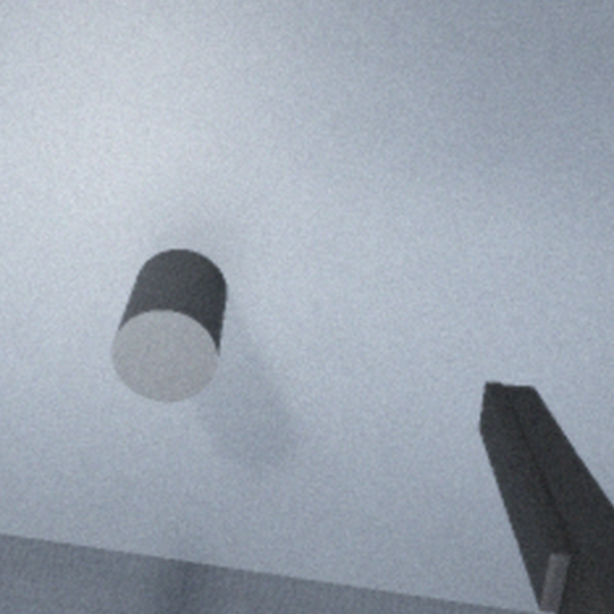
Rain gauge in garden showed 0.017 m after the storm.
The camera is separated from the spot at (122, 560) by 0.21 m.
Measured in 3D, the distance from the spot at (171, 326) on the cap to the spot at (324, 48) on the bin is 0.06 m.
